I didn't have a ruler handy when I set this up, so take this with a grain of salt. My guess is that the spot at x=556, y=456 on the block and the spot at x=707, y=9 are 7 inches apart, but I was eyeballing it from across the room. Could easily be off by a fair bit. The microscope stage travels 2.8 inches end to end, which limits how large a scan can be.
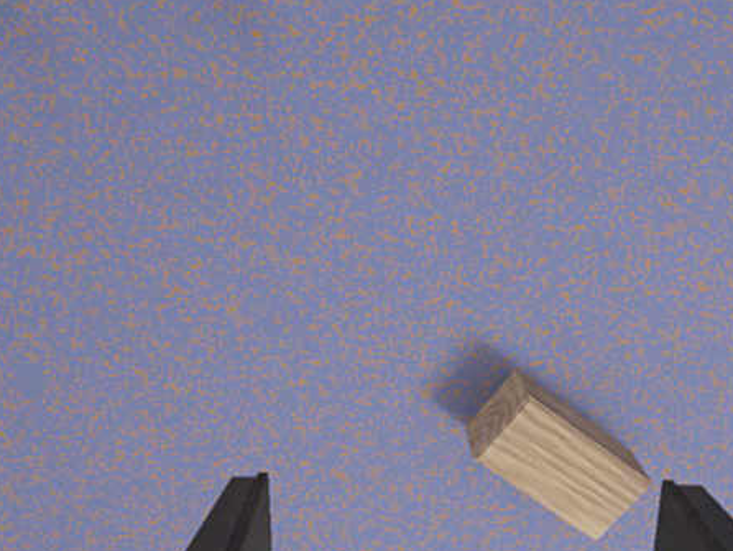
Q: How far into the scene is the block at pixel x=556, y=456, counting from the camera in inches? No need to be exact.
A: 9 inches
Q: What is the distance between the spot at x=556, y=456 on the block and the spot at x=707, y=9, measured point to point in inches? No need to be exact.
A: 6 inches
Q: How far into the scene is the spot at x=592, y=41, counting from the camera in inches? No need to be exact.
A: 9 inches
